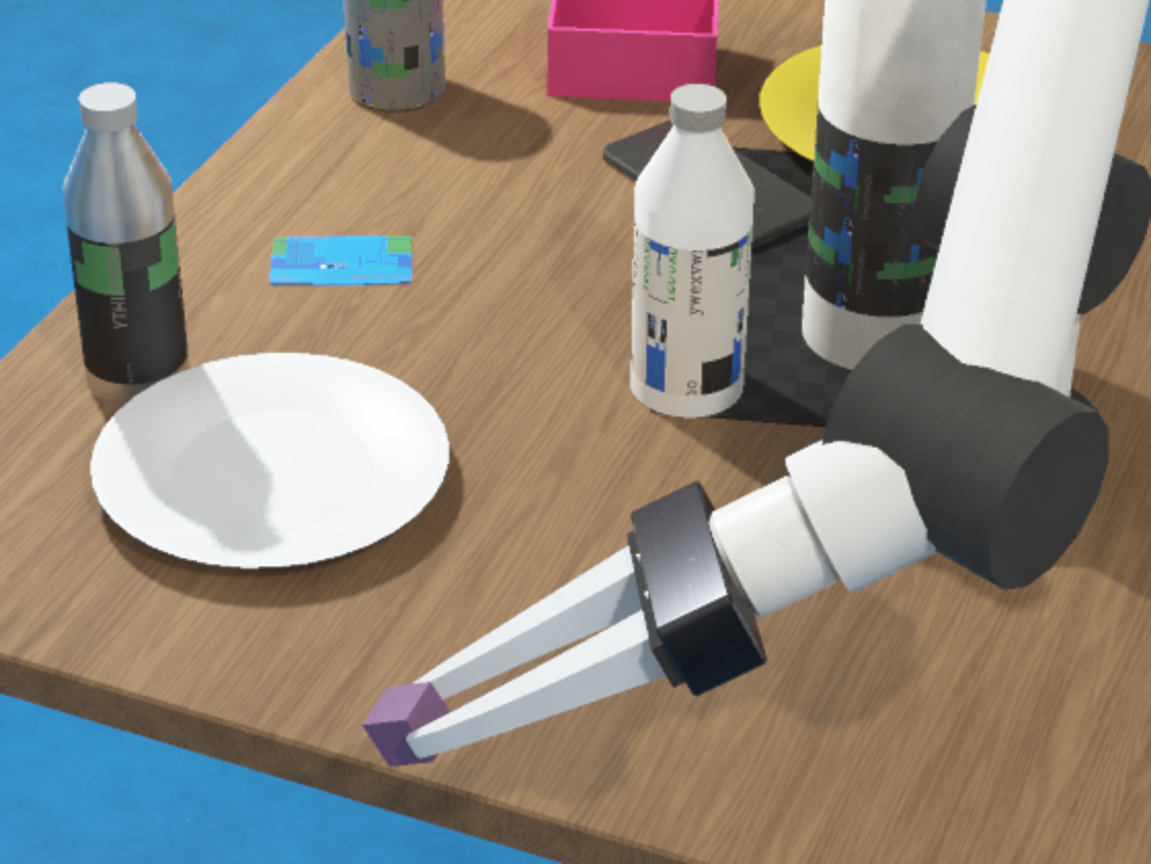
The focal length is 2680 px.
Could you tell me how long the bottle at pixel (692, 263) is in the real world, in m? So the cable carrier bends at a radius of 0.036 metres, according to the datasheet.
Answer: 0.196 metres
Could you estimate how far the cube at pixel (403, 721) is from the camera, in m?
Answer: 1.16 metres
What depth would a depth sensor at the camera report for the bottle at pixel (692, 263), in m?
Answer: 1.47 metres
